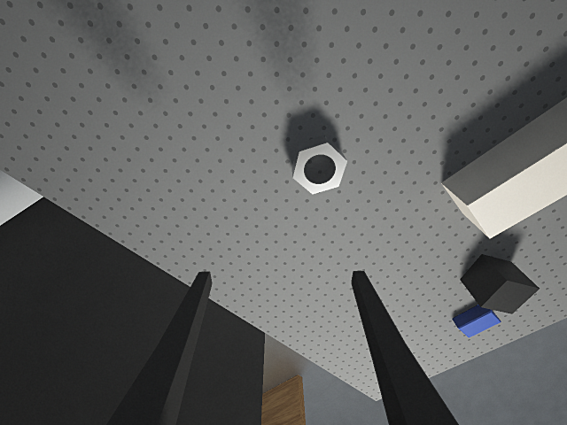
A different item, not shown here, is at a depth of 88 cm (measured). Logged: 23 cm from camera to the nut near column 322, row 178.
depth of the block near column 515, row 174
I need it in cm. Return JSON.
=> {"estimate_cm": 19.9}
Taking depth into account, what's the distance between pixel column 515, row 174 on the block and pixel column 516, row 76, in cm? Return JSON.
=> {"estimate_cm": 7.1}
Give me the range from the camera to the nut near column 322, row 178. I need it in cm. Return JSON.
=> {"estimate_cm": 23}
